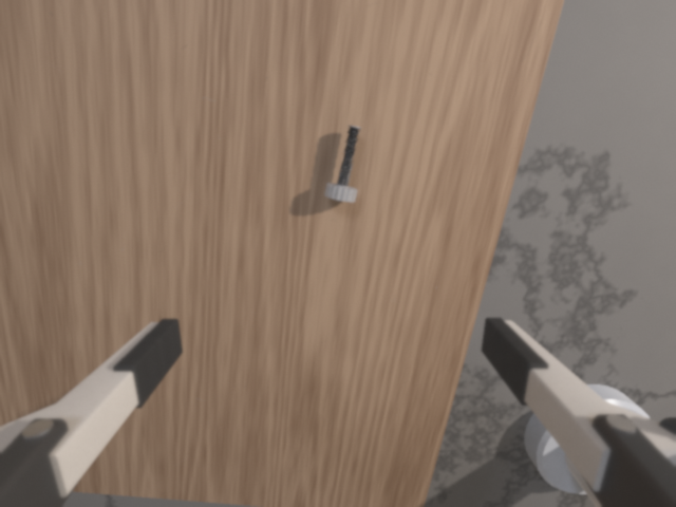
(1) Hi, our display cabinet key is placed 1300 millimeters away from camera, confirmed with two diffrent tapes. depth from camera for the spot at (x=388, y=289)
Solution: 243 millimeters.
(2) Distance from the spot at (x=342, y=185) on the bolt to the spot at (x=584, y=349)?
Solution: 219 millimeters.
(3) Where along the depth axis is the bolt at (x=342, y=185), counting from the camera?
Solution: 210 millimeters.
